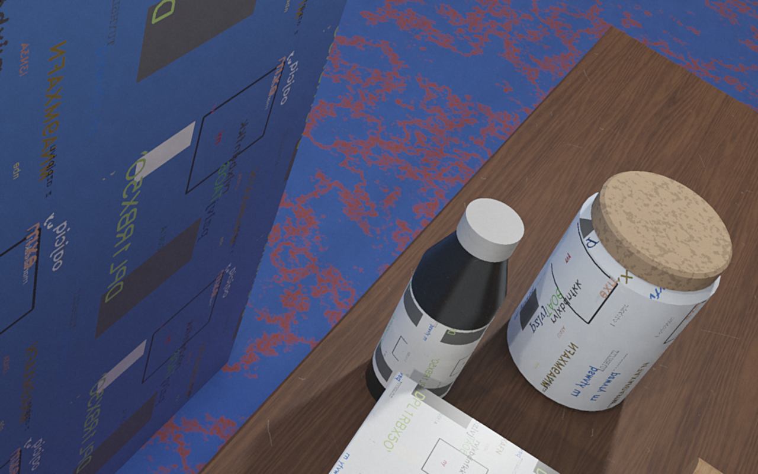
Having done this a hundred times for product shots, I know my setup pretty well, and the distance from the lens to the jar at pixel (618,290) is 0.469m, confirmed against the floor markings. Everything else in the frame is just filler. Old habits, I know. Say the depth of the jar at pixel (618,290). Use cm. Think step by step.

Depth = 46.9 cm (your figure)
Answer: 46.9 cm
